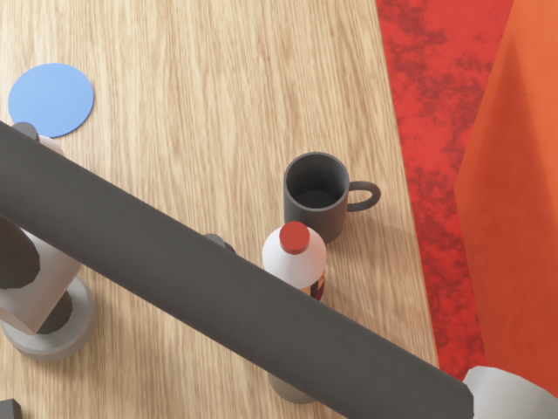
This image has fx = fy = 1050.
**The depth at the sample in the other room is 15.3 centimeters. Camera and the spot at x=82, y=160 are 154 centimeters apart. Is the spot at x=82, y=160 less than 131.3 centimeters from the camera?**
No

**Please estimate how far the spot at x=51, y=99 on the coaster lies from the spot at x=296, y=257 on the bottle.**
Straight line: 51.7 centimeters.

